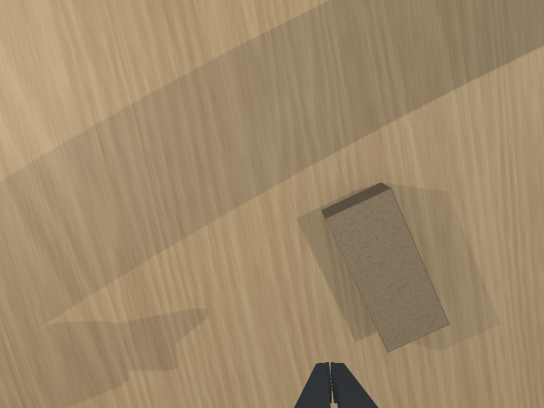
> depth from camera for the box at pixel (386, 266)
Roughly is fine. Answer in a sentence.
It's 24 cm away.
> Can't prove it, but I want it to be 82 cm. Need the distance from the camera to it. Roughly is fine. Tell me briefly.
About 24 cm from the camera.
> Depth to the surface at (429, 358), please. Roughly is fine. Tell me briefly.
Close to 28 cm.
